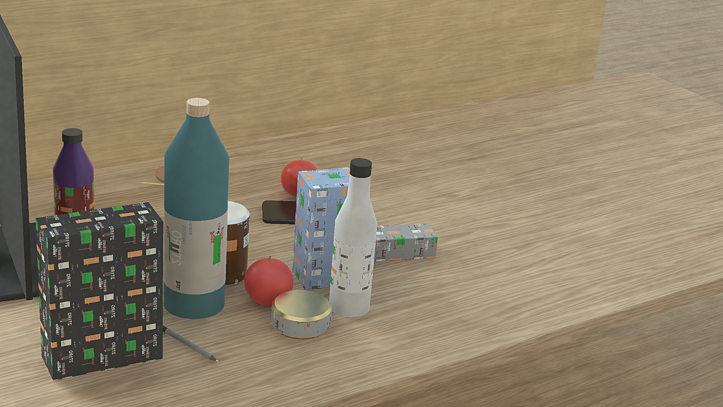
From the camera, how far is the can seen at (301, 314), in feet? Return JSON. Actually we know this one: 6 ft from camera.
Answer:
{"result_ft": 6}
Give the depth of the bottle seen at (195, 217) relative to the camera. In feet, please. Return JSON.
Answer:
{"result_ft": 6}
